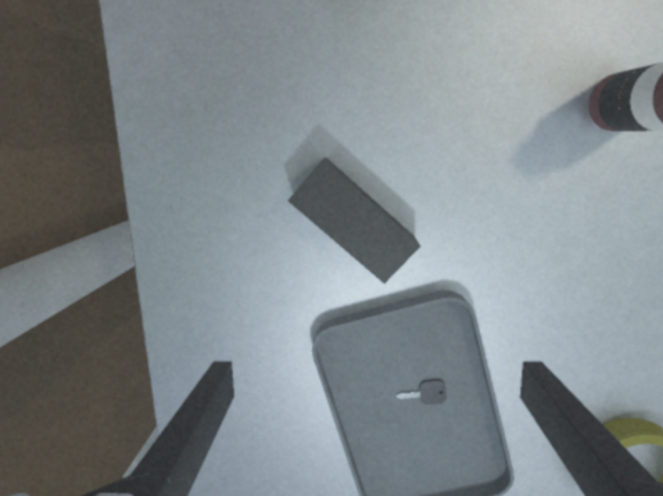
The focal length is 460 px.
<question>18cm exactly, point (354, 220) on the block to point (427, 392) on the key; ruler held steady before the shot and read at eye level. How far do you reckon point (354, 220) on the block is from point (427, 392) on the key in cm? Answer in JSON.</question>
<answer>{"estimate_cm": 18}</answer>
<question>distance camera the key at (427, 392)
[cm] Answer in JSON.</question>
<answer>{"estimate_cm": 41.5}</answer>
